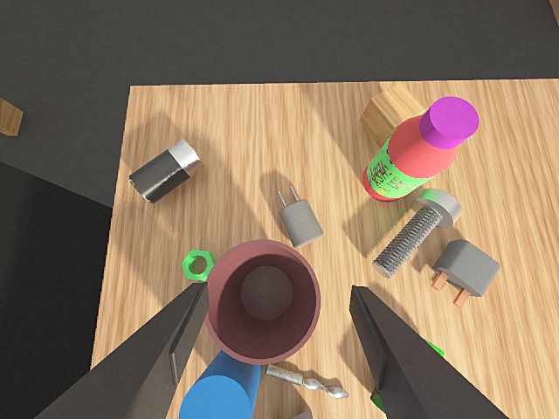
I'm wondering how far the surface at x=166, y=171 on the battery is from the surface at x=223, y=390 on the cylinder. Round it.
18 cm

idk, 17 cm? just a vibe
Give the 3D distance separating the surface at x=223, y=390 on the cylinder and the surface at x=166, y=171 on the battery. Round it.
18 cm

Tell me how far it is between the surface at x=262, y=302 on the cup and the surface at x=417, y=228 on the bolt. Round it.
15 cm

